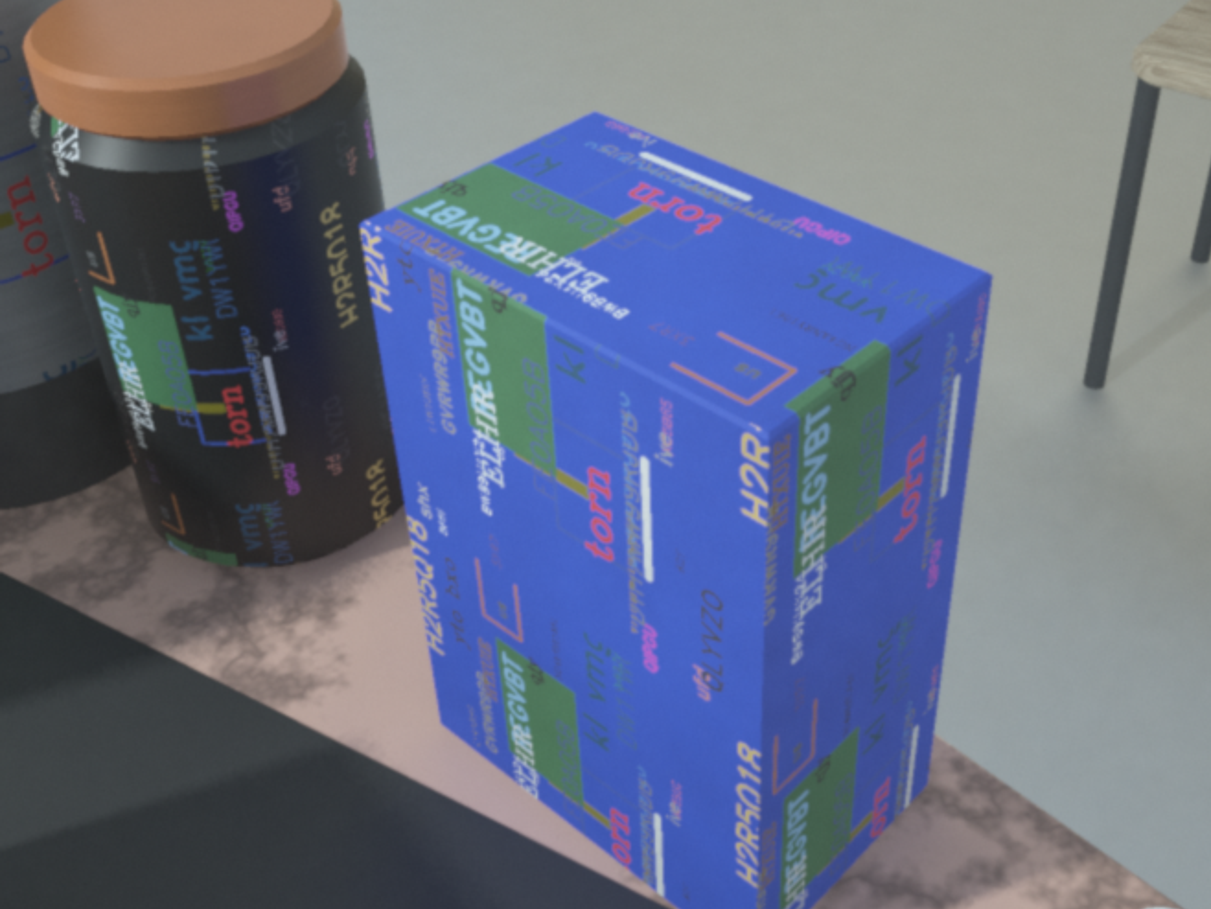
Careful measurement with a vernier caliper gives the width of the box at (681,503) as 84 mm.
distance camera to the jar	249 mm
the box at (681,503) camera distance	181 mm
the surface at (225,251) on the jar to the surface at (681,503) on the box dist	109 mm
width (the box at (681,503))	84 mm
